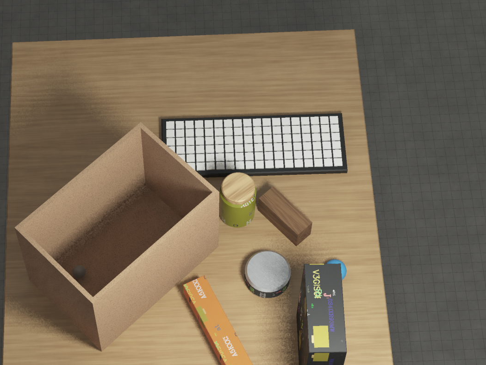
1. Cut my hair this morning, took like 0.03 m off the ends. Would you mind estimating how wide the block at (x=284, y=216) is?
0.05 m
